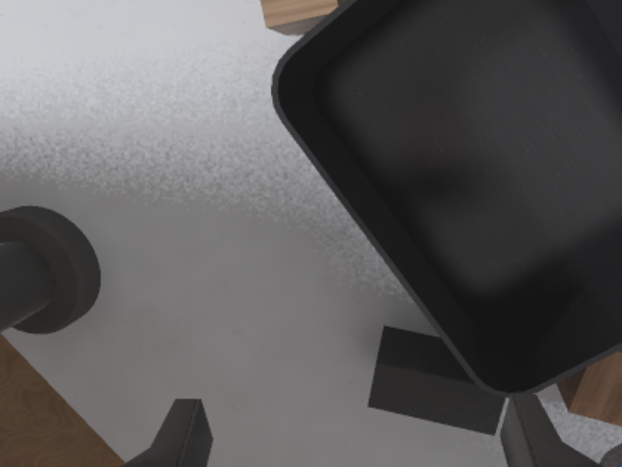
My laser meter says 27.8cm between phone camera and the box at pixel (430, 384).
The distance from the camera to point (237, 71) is 30.4cm.
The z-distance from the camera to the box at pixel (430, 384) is 27.8cm.
